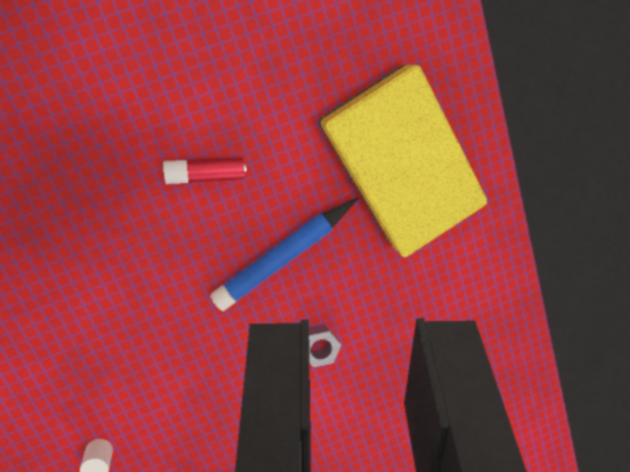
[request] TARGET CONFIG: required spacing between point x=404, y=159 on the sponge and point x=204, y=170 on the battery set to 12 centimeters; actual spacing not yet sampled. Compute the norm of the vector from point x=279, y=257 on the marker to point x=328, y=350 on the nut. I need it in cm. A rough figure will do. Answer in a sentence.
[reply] It's about 9 centimeters.
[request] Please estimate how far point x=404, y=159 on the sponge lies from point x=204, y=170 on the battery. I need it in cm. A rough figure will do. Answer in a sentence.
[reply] It's about 13 centimeters.
